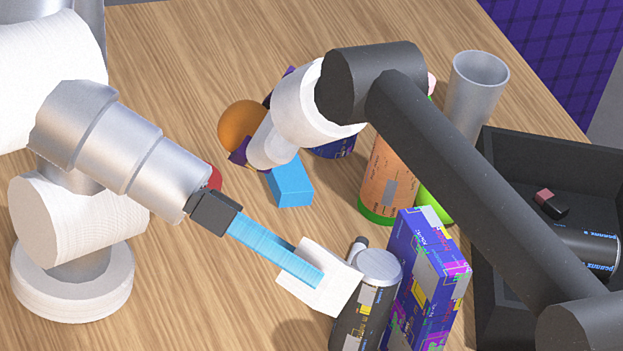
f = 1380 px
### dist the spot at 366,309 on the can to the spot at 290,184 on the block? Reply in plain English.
Between the spot at 366,309 on the can and the spot at 290,184 on the block, the distance is 0.268 m.

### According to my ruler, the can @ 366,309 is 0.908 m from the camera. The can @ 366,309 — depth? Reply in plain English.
Seen from the camera, the can @ 366,309 lies at a depth of 0.908 m.

